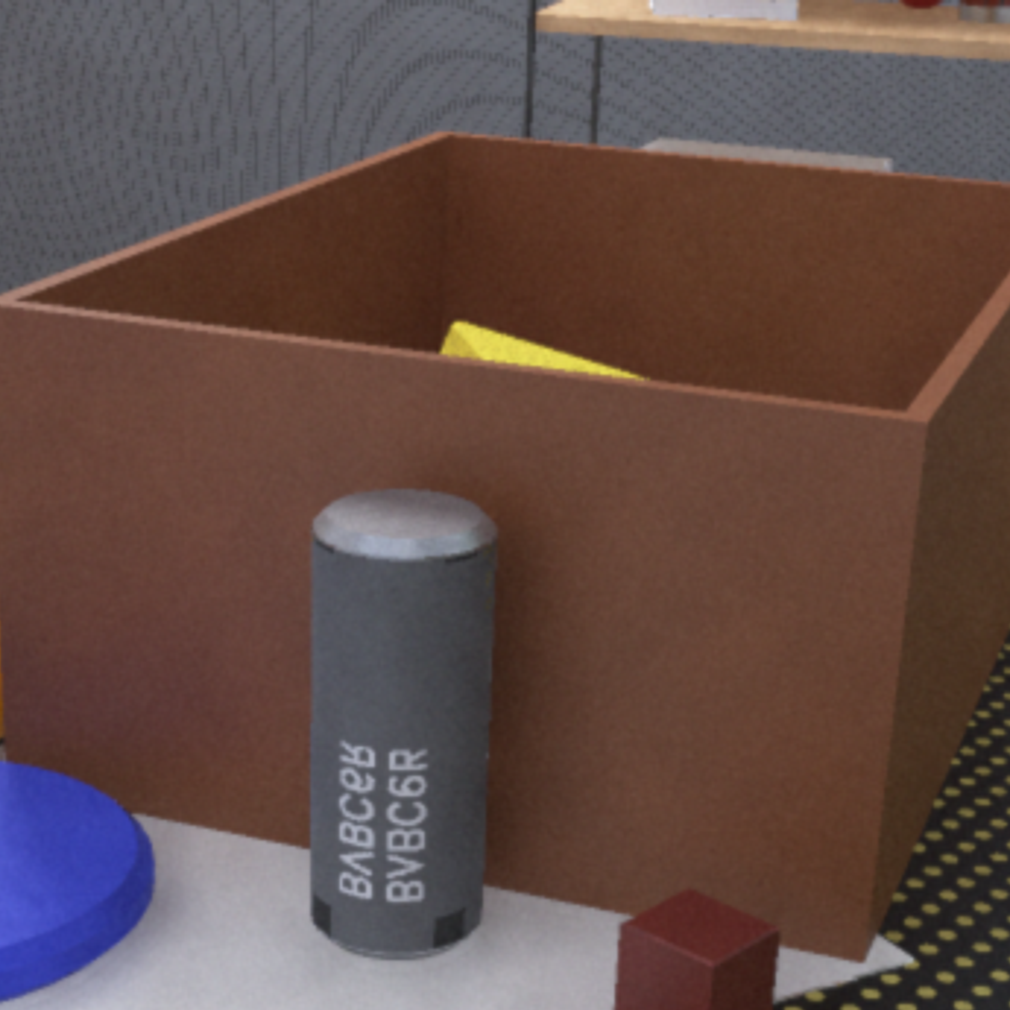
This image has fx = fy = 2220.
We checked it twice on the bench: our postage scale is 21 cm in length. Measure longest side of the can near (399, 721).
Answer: 13.9 cm.
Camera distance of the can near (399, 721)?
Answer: 63.2 cm.
